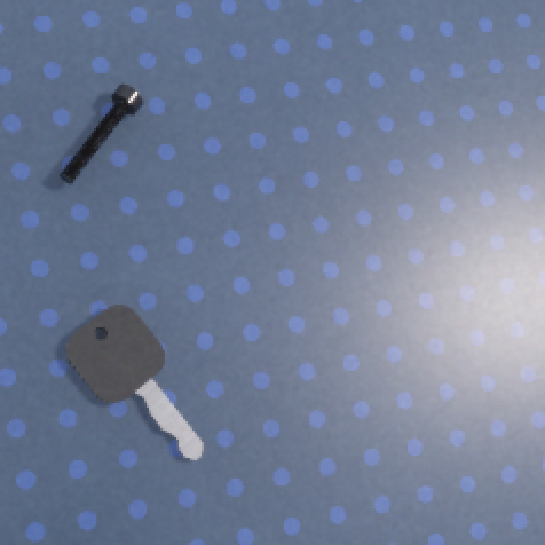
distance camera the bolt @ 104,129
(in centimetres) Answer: Roughly 25.7 centimeters from the viewpoint.
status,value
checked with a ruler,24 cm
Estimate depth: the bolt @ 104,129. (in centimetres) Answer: 24 centimeters, as you mentioned.
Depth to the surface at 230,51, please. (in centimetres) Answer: The depth is 26.5 centimeters.
